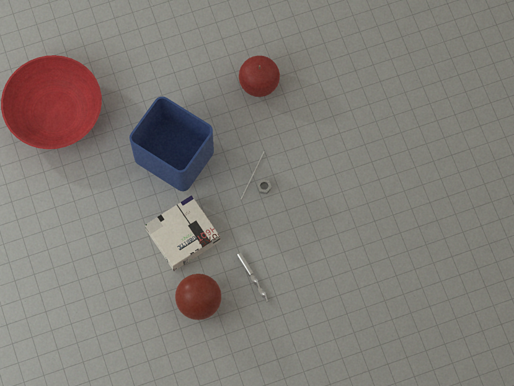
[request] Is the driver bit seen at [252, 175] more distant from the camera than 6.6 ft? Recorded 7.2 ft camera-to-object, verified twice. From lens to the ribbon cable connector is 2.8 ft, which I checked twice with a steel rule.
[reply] Yes.
